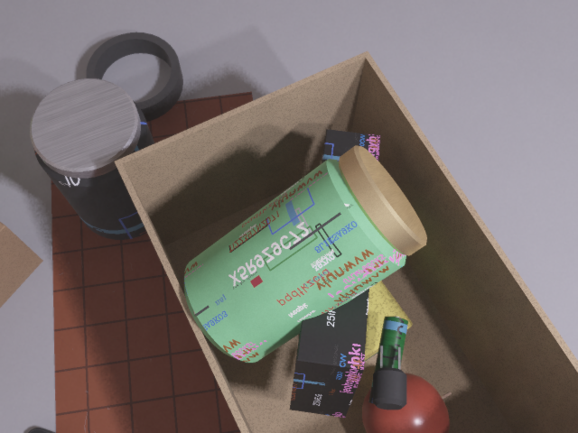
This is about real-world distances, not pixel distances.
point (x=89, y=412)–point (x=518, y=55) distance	0.54 m
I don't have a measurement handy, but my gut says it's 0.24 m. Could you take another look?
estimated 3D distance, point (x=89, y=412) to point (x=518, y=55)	0.54 m
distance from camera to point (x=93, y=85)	0.51 m
